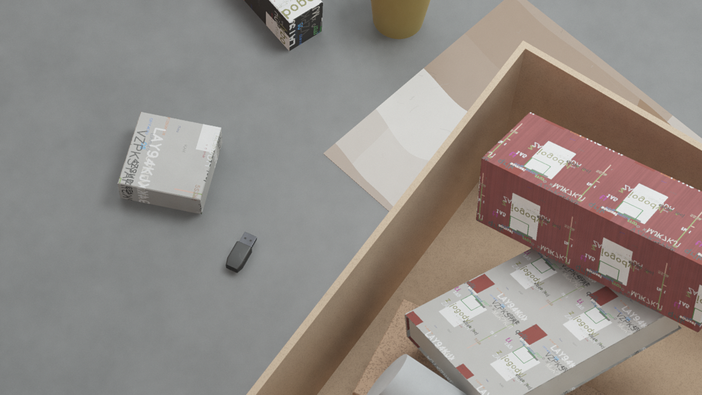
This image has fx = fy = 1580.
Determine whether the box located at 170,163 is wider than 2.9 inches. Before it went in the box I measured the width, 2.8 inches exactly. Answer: no
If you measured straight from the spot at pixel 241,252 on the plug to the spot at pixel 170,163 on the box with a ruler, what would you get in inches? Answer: roughly 3.7 inches
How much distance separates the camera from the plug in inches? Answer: roughly 49.5 inches
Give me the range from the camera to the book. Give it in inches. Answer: roughly 43.5 inches
